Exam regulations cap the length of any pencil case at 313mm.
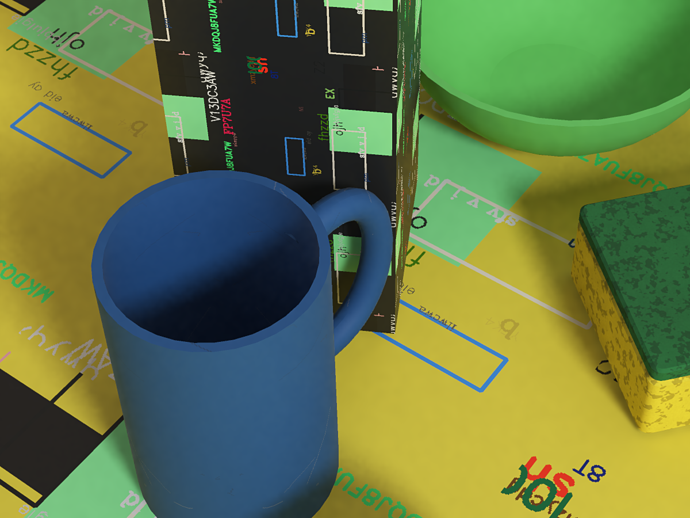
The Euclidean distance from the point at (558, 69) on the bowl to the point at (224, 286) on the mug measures 198mm.
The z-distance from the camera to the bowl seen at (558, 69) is 602mm.
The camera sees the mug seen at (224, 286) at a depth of 470mm.
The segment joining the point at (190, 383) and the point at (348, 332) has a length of 95mm.
